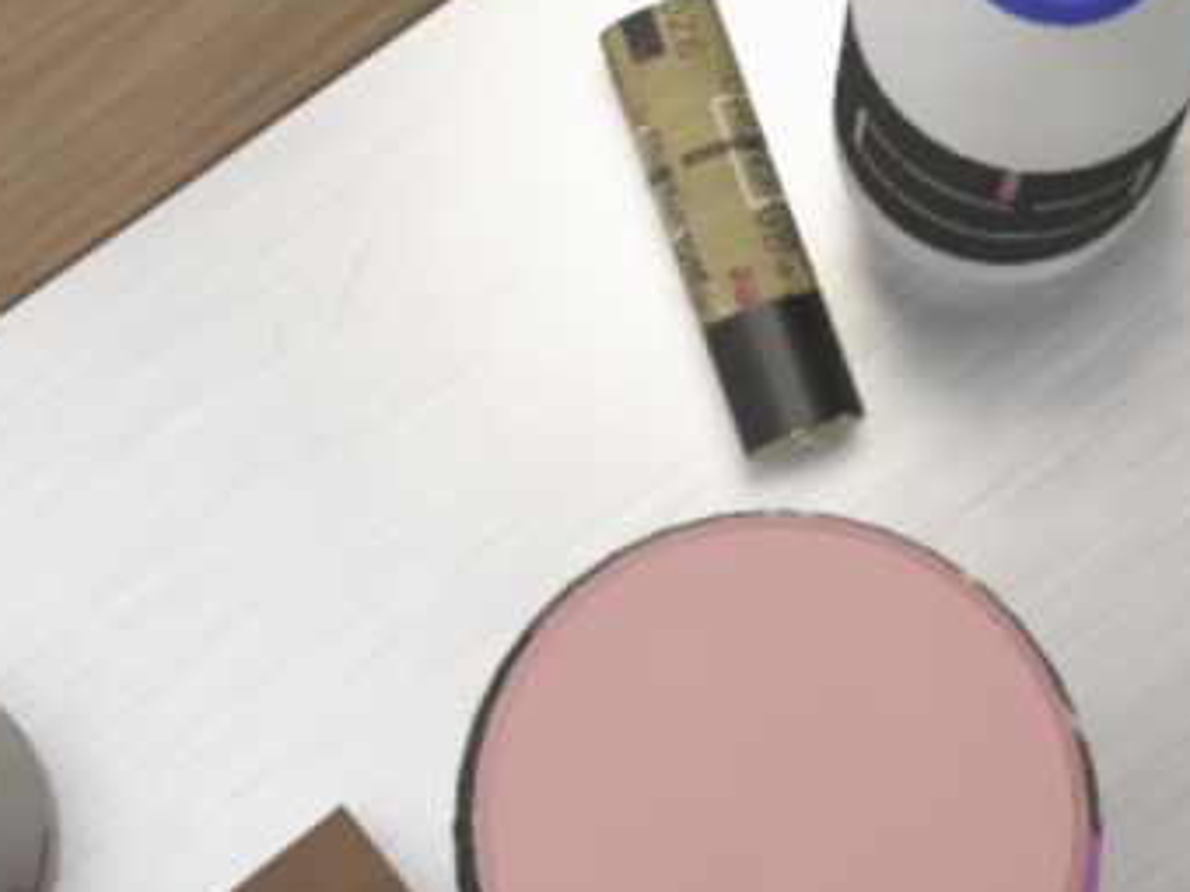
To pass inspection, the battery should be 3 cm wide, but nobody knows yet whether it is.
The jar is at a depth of 63.1 cm.
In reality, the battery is 1.8 cm wide.
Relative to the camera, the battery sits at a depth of 72.7 cm.
